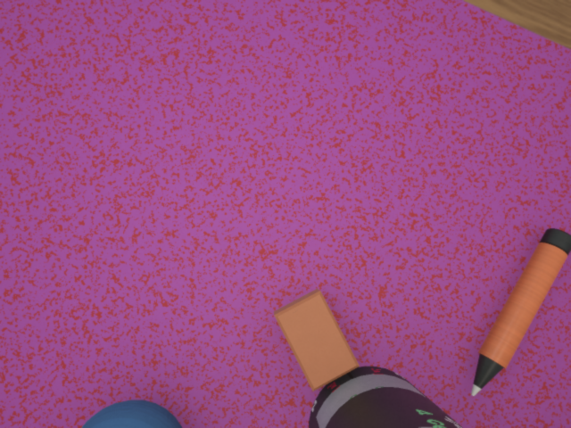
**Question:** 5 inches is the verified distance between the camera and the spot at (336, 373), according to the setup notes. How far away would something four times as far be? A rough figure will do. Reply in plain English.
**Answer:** Going by the figure you gave, it's 20 inches.

